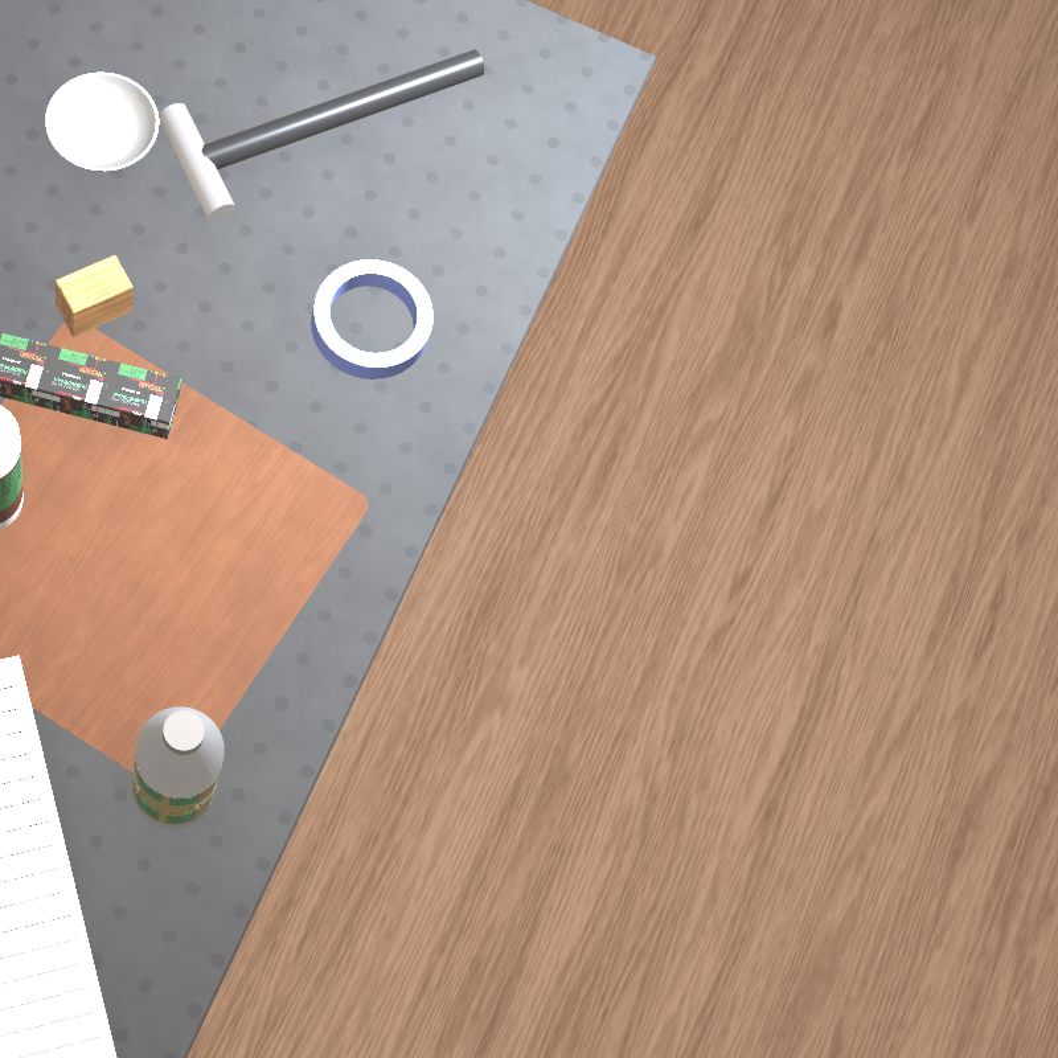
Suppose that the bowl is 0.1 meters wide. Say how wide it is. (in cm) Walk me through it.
Real size = 10.0 cm (from the question)
No estimate is needed, so the answer is 10.0 cm.
